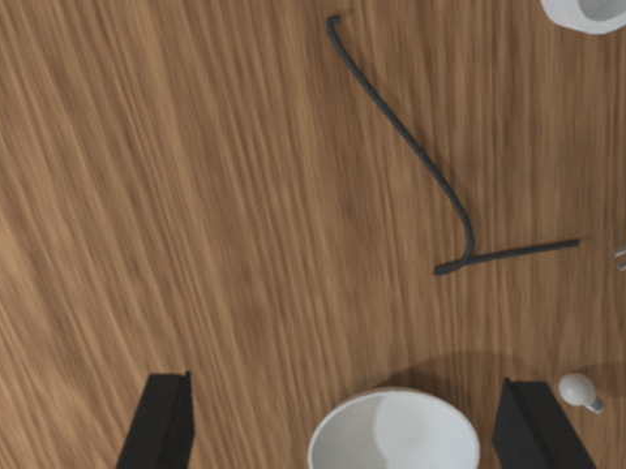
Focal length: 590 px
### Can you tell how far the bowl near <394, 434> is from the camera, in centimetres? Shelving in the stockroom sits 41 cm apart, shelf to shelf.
It's 51 cm away.

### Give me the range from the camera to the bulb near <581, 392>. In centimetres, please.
Looks like 46 cm.

